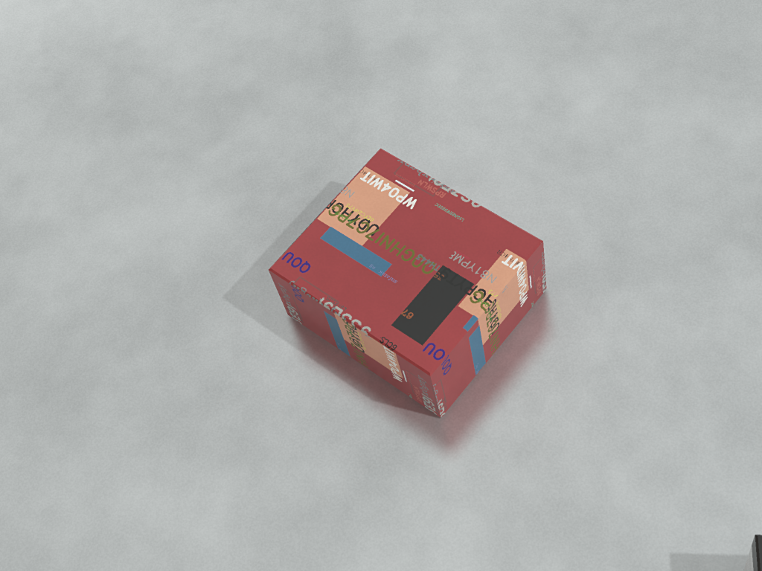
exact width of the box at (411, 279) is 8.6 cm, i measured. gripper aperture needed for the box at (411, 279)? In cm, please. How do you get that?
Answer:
Physical size: about 8.6 cm, as given
There's nothing to calculate: the width is 8.6 cm.
